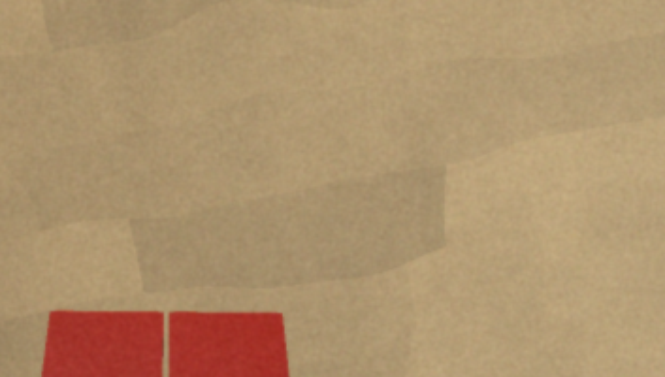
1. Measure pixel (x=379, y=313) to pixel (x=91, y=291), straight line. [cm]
Approx. 9.9 cm
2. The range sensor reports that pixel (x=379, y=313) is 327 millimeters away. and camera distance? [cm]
32.7 cm
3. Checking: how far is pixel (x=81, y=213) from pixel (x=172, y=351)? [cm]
Approx. 19.7 cm
